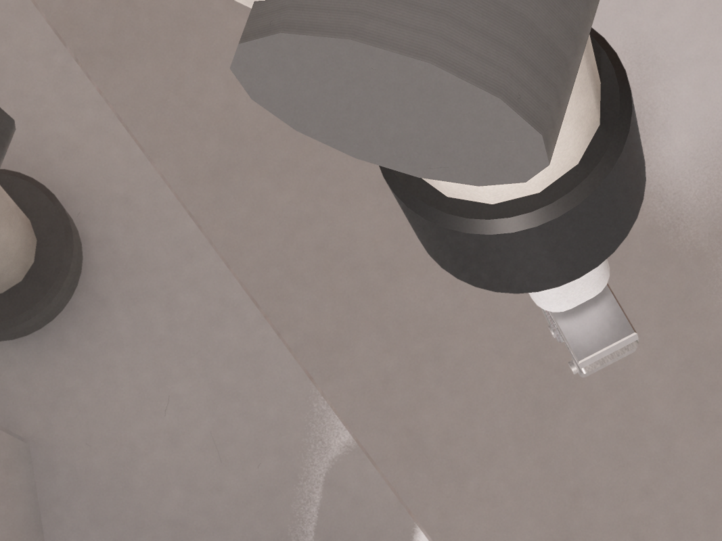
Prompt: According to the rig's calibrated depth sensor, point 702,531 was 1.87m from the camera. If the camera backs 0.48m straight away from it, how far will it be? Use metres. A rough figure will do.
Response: 2.35m.

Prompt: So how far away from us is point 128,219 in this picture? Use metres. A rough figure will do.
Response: 1.05m.

